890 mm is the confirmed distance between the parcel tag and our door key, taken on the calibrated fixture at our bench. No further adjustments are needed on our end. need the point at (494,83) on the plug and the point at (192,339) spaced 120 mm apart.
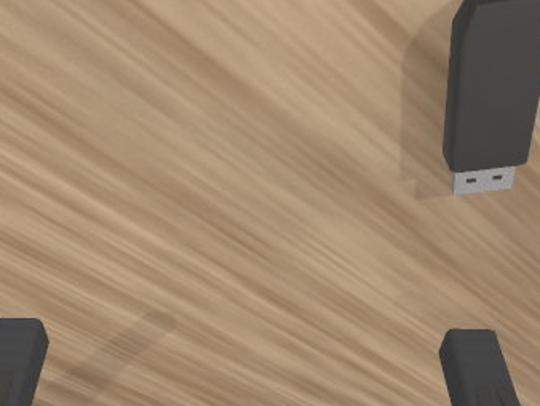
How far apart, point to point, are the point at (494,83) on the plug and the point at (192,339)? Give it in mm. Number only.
124
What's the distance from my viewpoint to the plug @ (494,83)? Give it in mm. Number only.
137
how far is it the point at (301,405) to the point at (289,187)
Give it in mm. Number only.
106
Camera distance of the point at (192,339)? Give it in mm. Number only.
206
